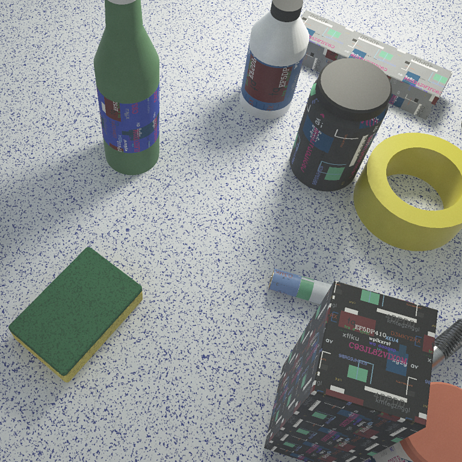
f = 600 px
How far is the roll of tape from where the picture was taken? It's 25.2 inches away.
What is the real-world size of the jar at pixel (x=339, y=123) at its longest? Looks like 5.5 inches.
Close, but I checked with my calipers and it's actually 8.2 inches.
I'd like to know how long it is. It's 8.2 inches long.
